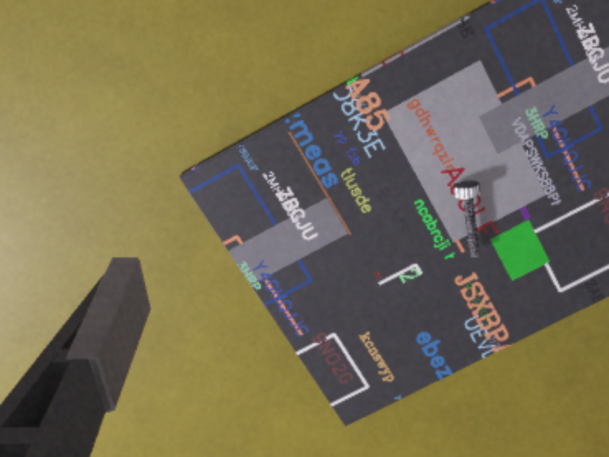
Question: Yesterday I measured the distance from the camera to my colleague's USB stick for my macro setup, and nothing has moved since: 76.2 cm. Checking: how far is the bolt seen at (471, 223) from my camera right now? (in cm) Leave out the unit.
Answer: 29.4

